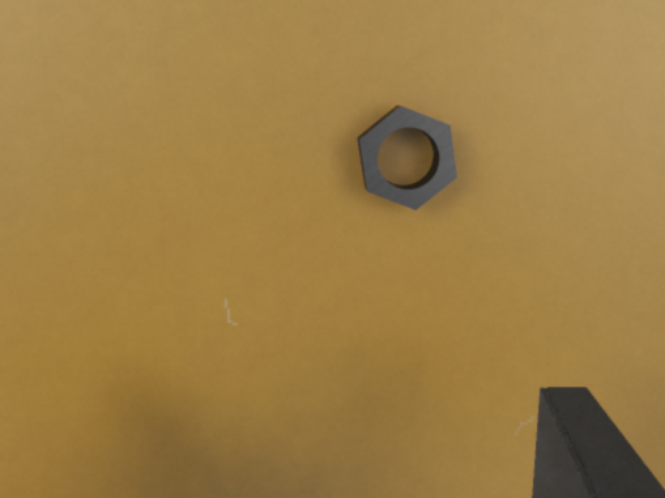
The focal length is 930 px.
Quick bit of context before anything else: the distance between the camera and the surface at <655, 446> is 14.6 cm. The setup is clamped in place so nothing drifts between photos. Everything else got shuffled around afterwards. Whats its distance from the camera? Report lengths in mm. It's 146 mm away.
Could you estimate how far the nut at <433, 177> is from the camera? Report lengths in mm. It's 131 mm away.
